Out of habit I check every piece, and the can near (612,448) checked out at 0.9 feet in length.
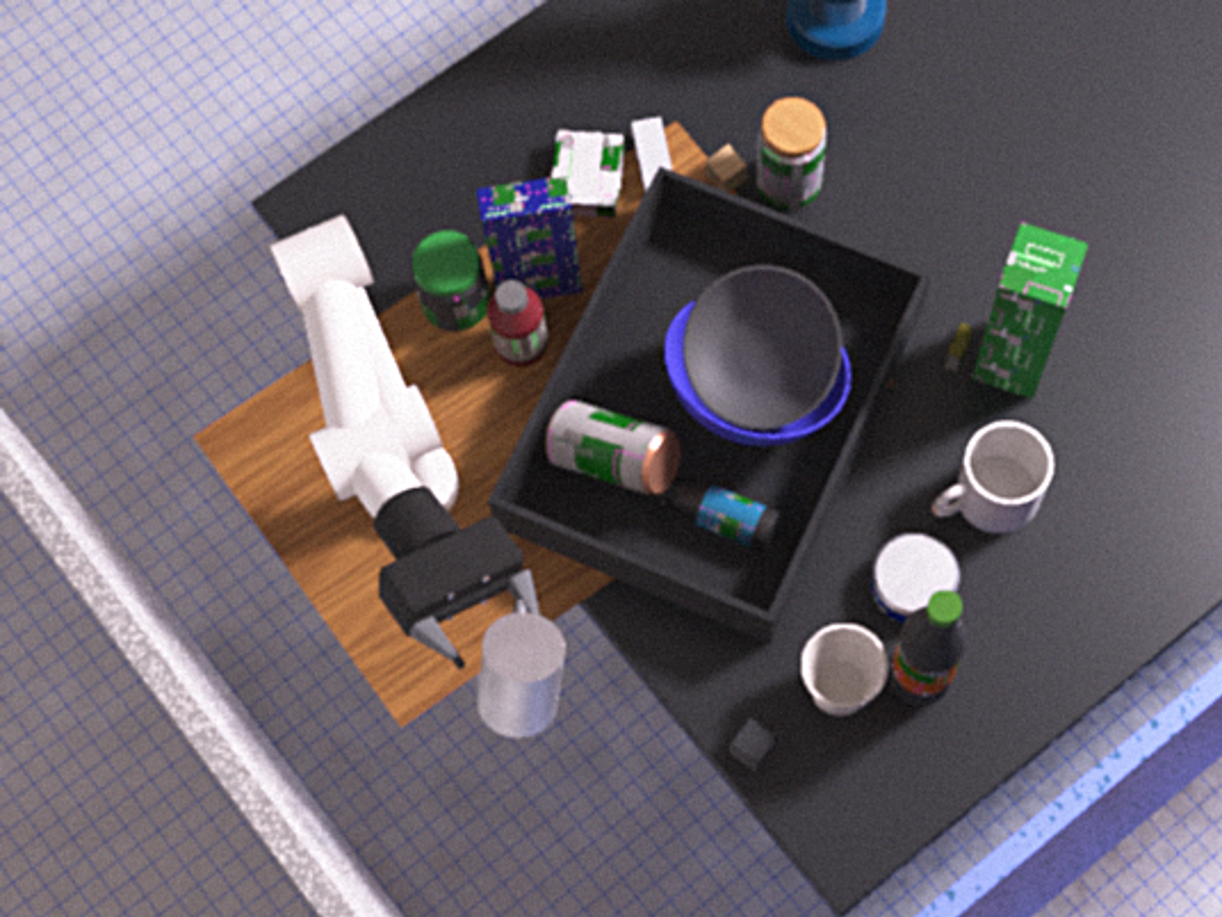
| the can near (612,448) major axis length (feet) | 0.9 |
